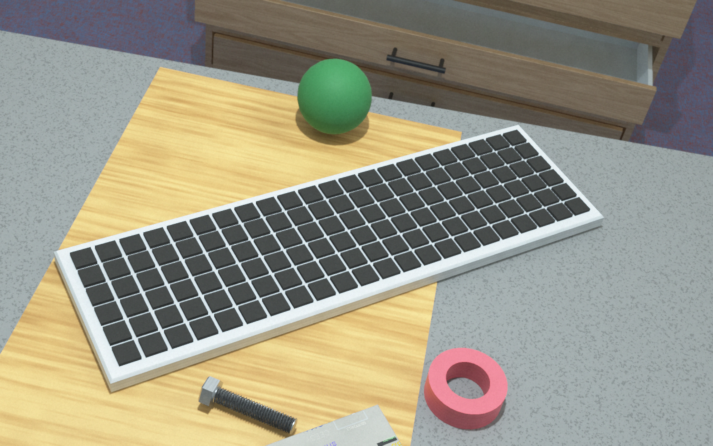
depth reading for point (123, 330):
69.1 cm
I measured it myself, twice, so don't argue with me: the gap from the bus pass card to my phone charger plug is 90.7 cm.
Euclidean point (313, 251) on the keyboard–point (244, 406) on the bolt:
14.9 cm
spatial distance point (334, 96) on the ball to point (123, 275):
24.3 cm
